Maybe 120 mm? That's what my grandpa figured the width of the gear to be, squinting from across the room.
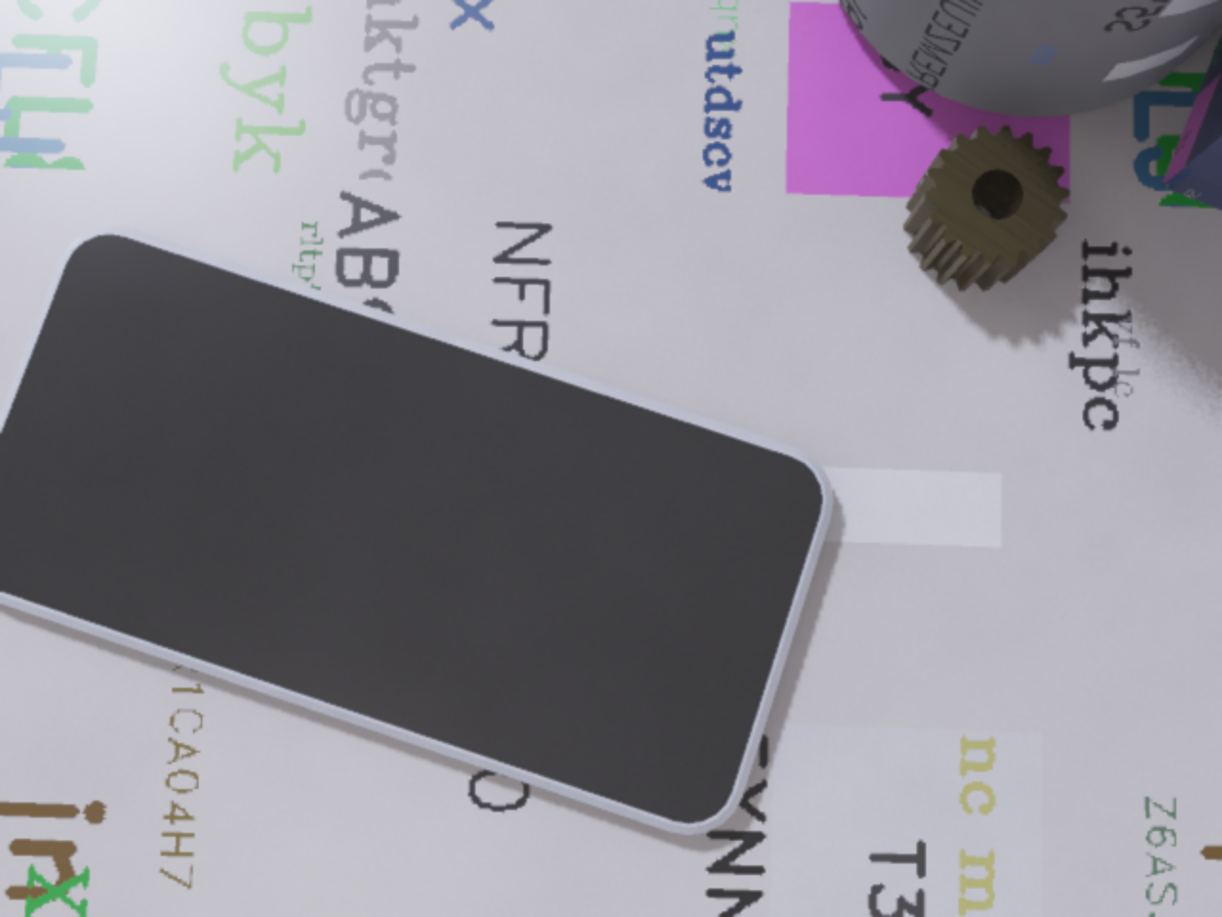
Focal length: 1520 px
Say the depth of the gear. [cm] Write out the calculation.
Actual size ≈ 3.0 cm
Endpoints: (919, 266), (1049, 148)
Apparent size = √((1049 − 919)² + (266 − 148)²) = 176 px
Distance = focal length × actual size / apparent size = 1520 × 3.0 / 176 = 25.9 cm
